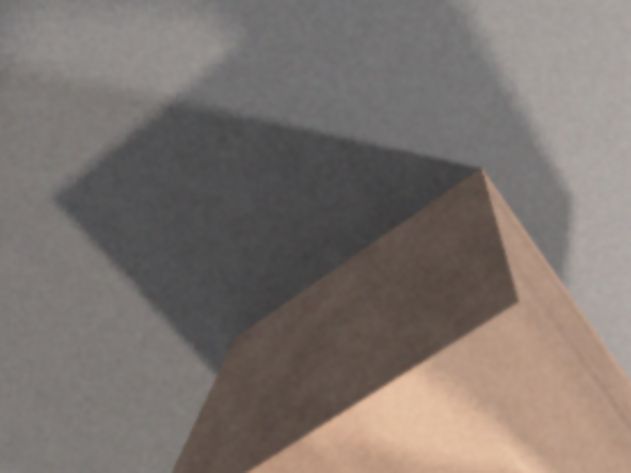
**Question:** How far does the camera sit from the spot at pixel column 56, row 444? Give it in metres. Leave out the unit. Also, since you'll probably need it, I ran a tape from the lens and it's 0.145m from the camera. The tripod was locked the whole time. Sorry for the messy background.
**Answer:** 0.145

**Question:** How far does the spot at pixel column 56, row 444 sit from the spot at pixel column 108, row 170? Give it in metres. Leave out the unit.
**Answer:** 0.053

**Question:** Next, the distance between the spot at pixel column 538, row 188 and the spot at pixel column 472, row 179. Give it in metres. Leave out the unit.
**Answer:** 0.011

